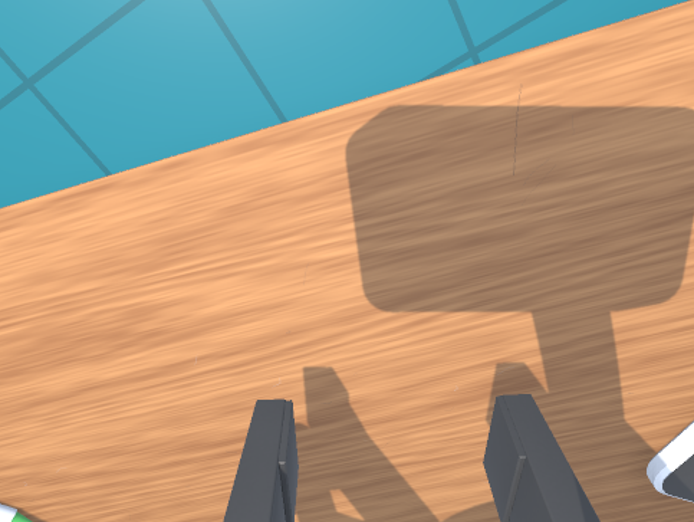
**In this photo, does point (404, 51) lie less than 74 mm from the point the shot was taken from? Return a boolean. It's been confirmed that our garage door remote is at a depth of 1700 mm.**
false

